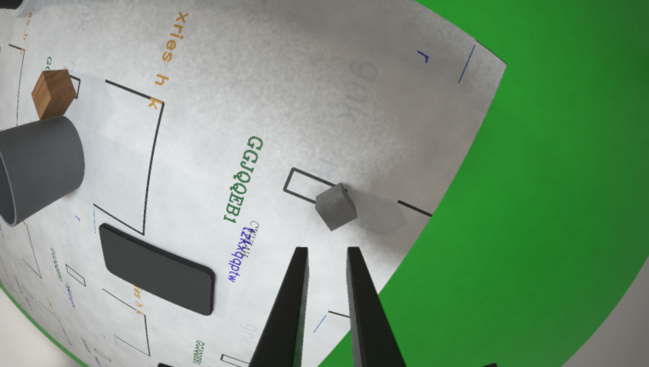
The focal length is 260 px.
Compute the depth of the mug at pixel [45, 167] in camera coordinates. 14.2 centimeters
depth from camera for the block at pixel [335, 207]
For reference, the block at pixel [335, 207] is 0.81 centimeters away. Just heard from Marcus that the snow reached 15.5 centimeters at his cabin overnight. That 0.81 centimeters doesn't fit this picture. I'd estimate 18.7 centimeters.
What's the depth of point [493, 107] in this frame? 87.9 centimeters
